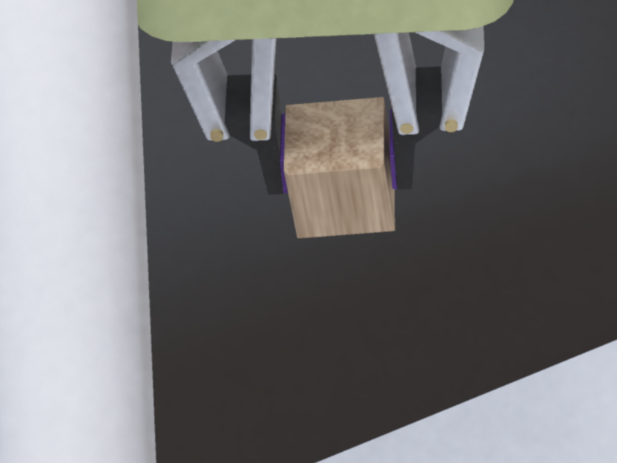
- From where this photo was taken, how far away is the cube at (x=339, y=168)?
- 904mm
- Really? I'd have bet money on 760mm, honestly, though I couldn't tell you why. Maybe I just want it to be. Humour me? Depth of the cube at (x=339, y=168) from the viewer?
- 904mm
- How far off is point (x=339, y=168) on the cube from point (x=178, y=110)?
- 333mm
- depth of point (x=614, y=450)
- 1213mm
